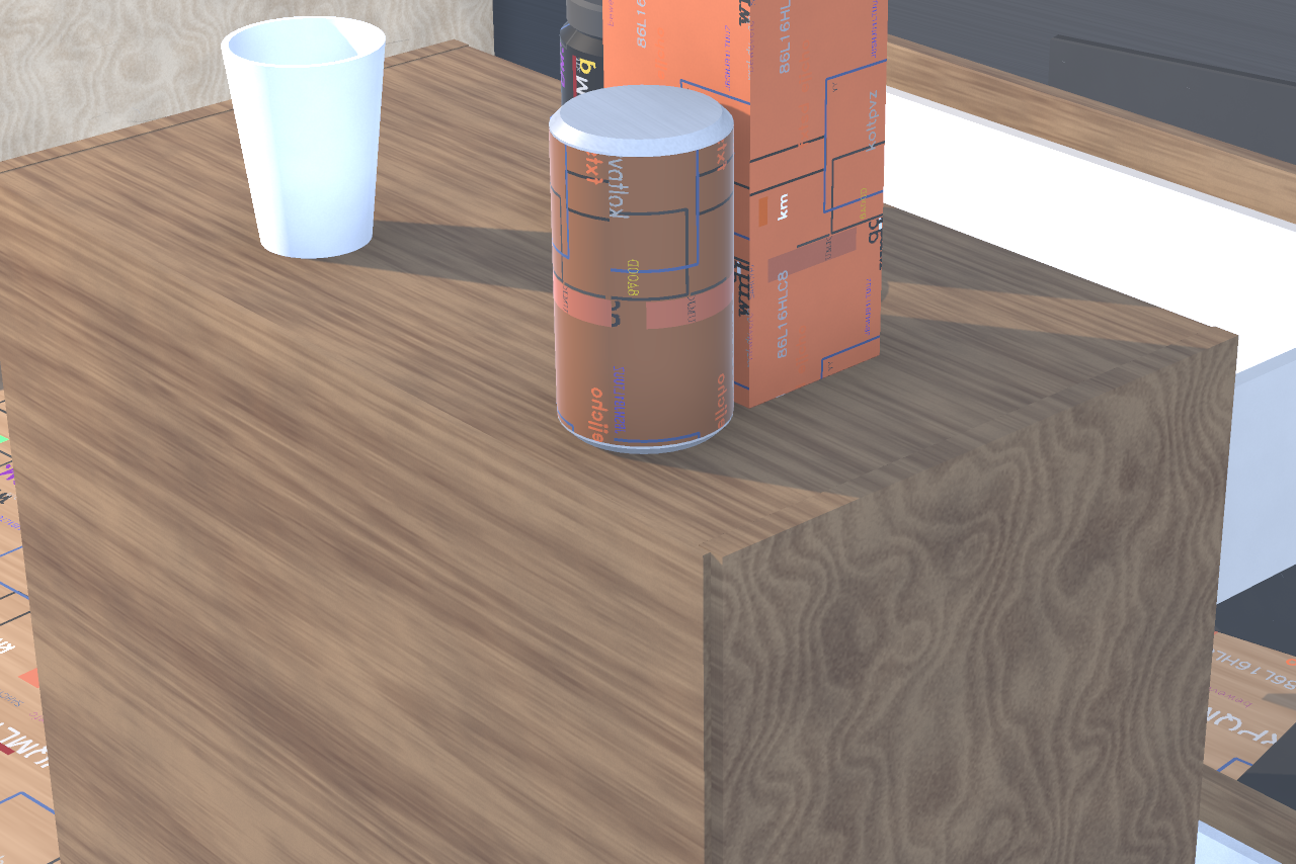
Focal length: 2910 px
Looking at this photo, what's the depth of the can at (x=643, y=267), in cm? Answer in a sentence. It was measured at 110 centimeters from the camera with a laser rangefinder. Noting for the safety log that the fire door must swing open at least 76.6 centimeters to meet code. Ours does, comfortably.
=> That's 110 centimeters.
